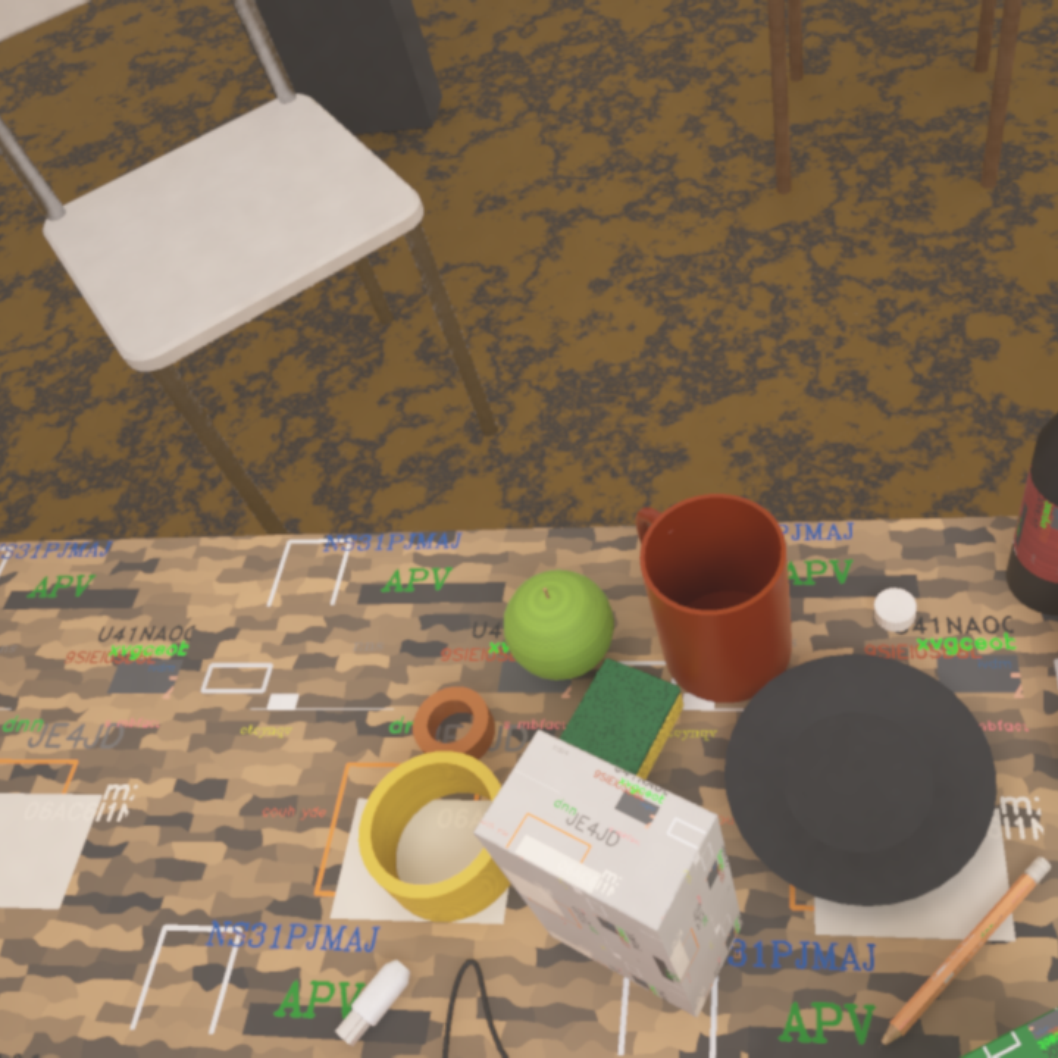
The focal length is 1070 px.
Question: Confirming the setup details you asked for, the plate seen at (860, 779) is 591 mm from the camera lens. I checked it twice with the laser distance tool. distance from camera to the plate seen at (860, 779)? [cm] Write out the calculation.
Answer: Depth ≈ 59.1 cm (from the question)
No estimate is needed, so the answer is 59.1 cm.
